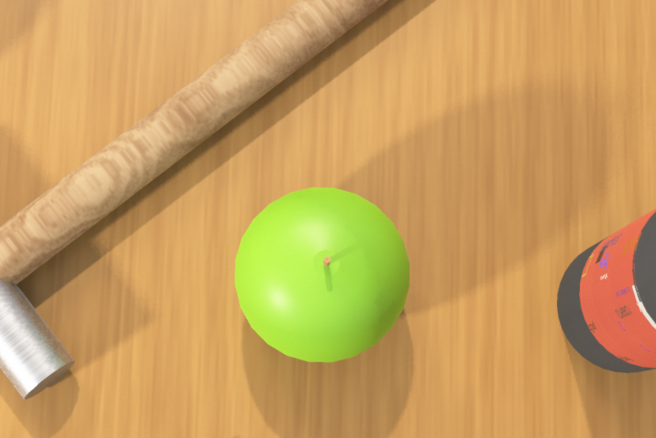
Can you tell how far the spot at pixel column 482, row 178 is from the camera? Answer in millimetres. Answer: around 567 millimetres
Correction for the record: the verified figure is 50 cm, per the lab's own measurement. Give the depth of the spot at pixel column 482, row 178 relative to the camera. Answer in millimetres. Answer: 500 millimetres
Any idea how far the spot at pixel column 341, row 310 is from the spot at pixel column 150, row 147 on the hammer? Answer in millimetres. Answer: around 103 millimetres
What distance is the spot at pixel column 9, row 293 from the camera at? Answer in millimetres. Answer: around 461 millimetres
